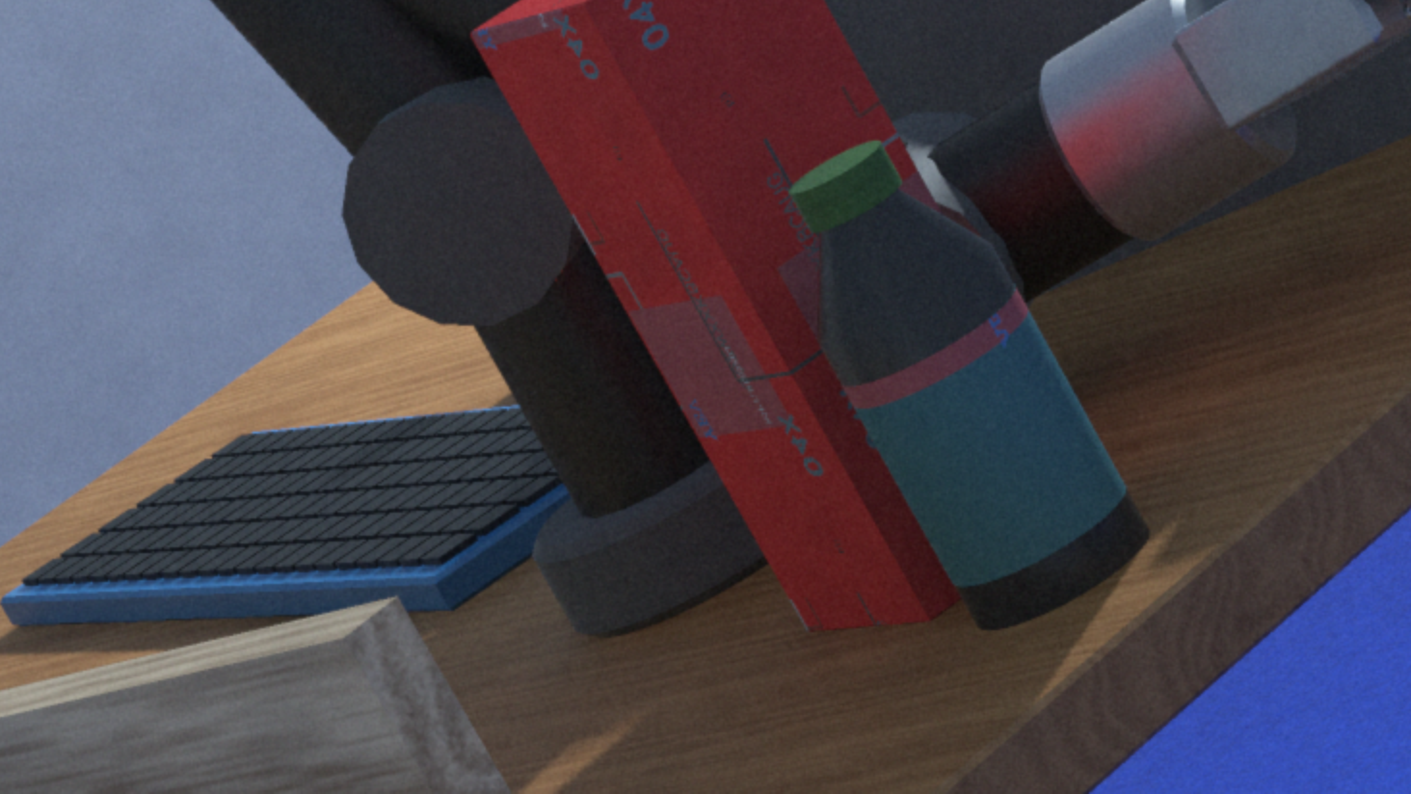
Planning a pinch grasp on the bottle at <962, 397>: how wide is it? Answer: roughly 0.06 m
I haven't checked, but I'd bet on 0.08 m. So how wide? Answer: roughly 0.06 m
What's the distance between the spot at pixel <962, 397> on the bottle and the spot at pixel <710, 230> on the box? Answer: roughly 0.1 m
